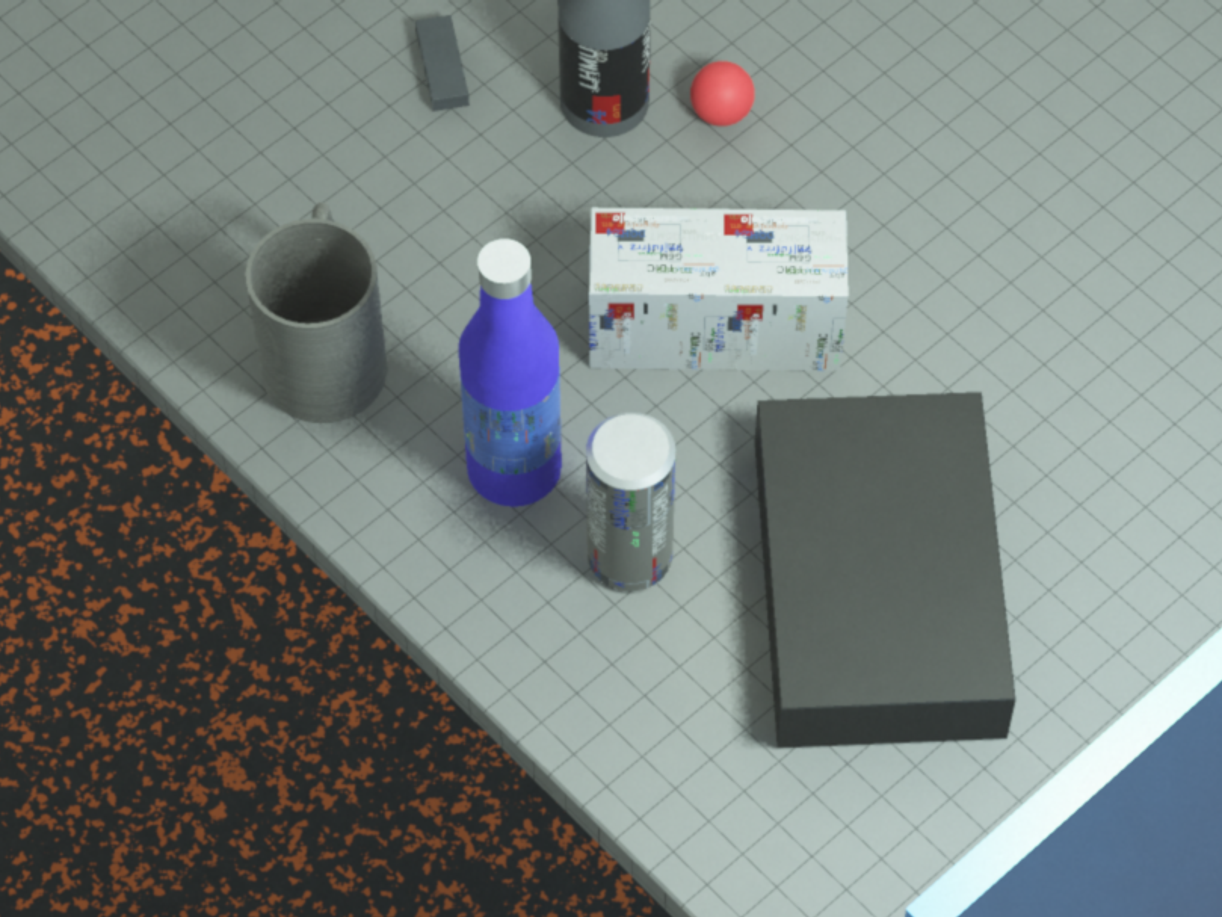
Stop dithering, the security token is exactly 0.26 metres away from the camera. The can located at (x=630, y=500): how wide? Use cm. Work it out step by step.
Depth ≈ 209.7 cm
Endpoints: (586, 502), (672, 502)
Size in the image = 672 - 586 = 86 px
Focal length ≈ 3530 px
Physical size = depth × size in the image / focal length = 209.7 × 86 / 3530 = 5.1 cm
